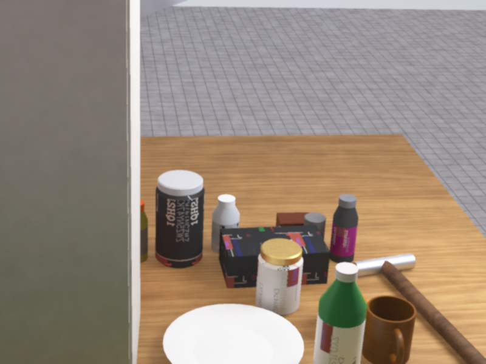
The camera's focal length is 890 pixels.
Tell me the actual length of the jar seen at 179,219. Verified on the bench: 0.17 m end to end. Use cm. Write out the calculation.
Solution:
True size = 17.0 cm (as stated)
There's nothing to calculate: the length is 17.0 cm.
